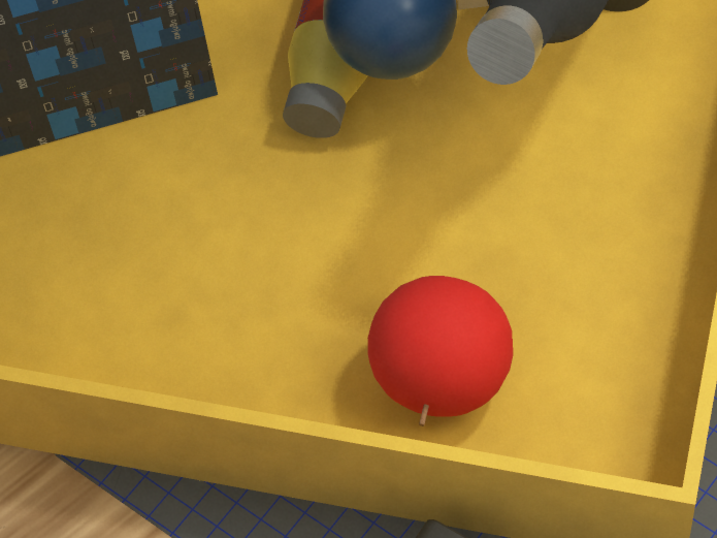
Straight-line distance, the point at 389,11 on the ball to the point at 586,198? 142 millimeters
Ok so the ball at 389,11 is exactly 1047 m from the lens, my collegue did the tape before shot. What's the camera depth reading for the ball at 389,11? Roughly 1047 millimeters. The 1047 m figure must have the wrong number or unit.
